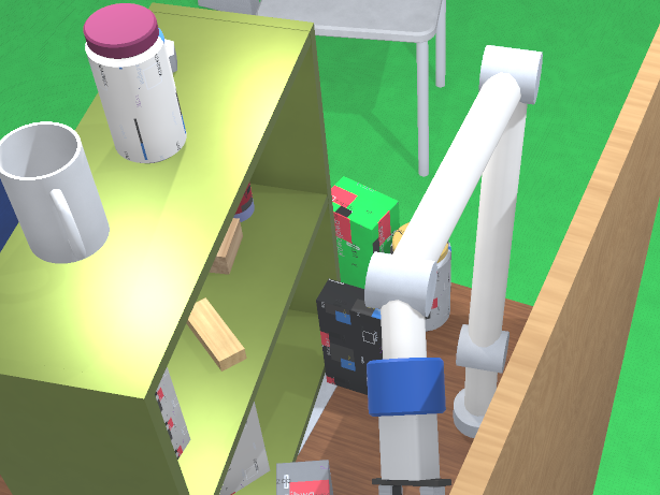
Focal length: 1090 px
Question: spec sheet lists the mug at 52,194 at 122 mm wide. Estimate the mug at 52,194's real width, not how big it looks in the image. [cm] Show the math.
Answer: Actual span ≈ 12.2 cm (from the question)
So the width is 12.2 cm.
